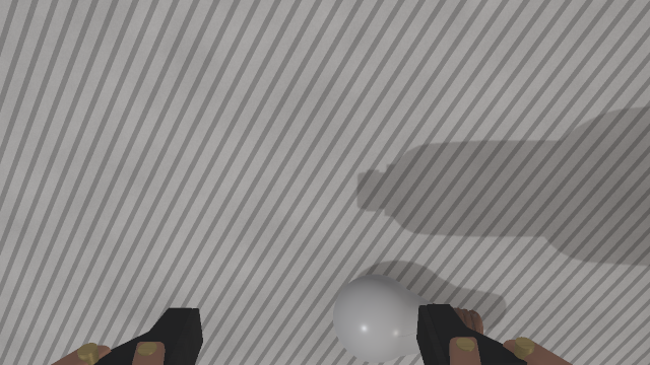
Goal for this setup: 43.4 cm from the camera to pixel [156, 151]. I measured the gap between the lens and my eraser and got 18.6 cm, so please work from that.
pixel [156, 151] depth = 23.1 cm
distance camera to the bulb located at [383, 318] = 21.4 cm
